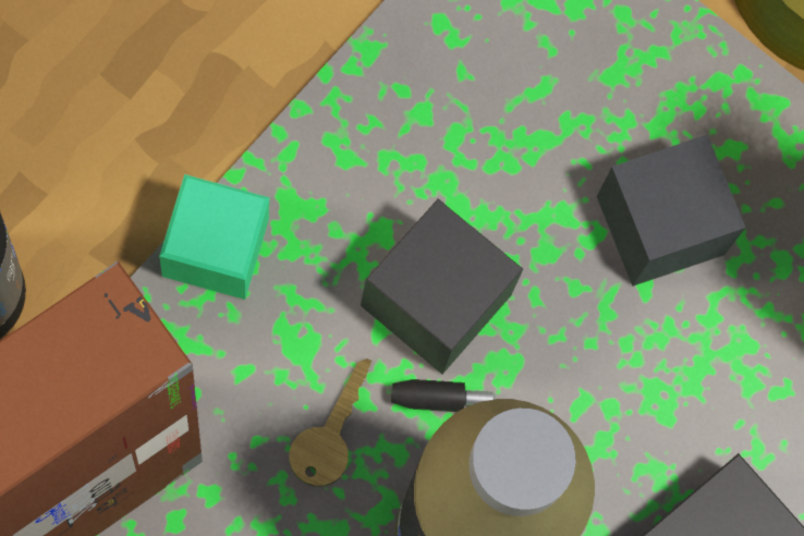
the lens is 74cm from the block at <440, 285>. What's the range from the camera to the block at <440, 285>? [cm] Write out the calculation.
Distance ≈ 74.0 cm (from the question)
Answer: 74.0 cm
